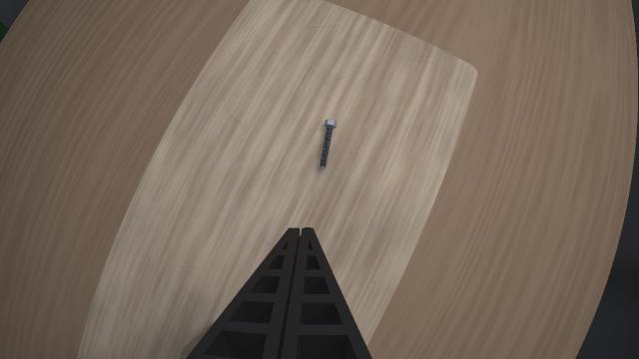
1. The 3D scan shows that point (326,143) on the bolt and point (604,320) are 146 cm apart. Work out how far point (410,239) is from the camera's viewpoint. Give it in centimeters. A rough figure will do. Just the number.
22
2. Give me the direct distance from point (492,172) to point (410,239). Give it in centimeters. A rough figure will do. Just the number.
9
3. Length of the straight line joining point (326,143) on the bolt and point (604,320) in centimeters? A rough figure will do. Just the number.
146
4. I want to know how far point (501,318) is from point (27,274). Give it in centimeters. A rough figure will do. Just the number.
43
